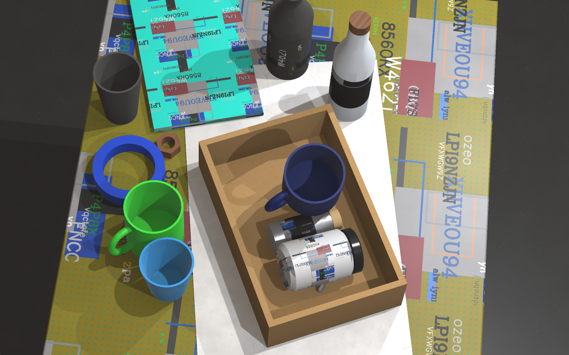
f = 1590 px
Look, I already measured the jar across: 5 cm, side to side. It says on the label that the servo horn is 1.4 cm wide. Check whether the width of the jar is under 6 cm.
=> yes
